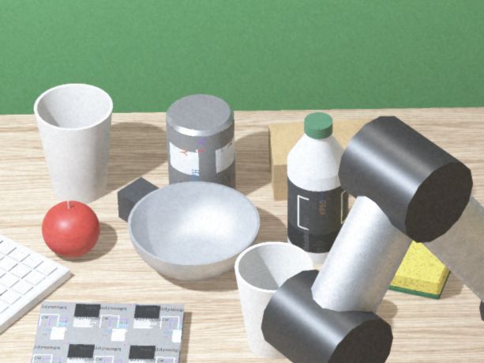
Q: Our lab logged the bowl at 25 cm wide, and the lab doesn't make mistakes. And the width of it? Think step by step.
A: Real span = 25.0 cm (given)
Answer: 25.0 cm
